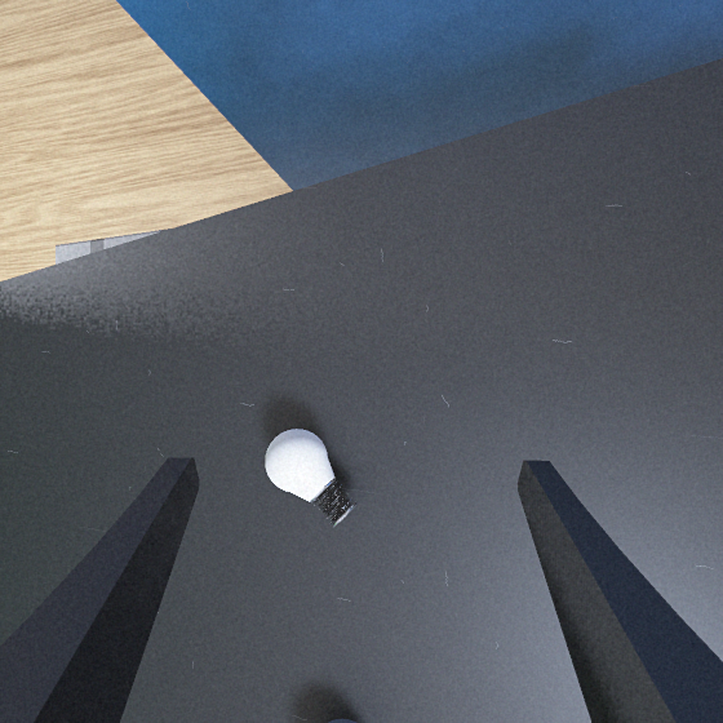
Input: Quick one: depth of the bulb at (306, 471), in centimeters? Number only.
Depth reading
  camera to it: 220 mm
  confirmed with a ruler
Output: 22
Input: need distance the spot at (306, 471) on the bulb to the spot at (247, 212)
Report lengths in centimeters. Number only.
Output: 15.3
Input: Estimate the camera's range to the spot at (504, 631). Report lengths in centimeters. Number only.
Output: 22.2
